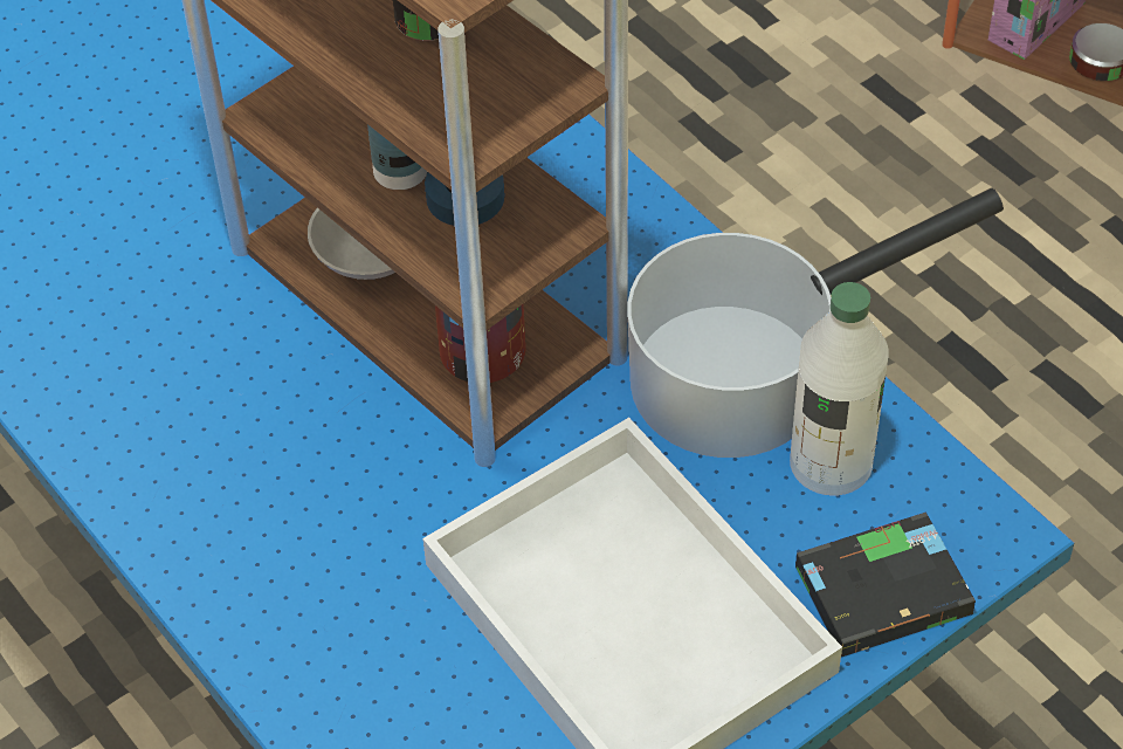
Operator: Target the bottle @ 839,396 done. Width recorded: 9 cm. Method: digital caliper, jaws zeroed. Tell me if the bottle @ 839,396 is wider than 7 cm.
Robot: yes
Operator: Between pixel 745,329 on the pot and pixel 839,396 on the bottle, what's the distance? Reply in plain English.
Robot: From pixel 745,329 on the pot to pixel 839,396 on the bottle it is 30 cm.
